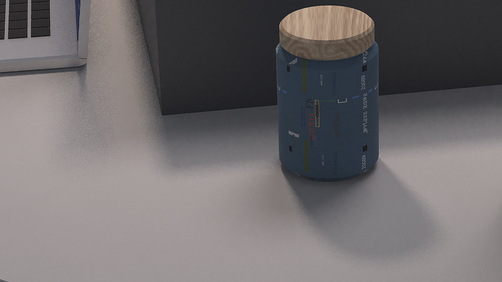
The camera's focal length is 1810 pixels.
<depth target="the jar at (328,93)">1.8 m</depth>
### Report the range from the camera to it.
No need to estimate: it's 1.8 m.

